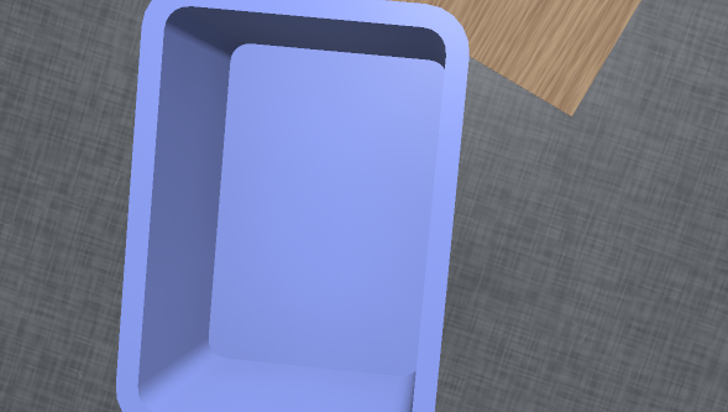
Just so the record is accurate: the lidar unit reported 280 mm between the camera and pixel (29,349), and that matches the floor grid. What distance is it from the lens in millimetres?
280 mm
